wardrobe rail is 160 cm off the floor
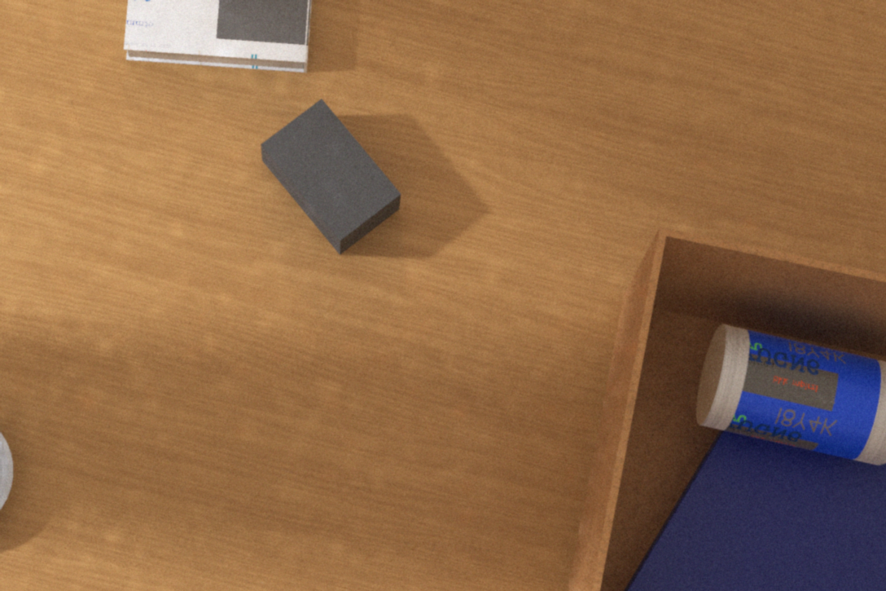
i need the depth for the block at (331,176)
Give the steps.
Actual size ≈ 8.7 cm
Opposite edges: (287, 124), (373, 228)
Size in pixels = √((373 − 287)² + (228 − 124)²) = 135 px
Focal length ≈ 2340 px
Depth = focal length × actual size ÷ size in pixels = 2340 × 8.7 ÷ 135 = 150.8 cm
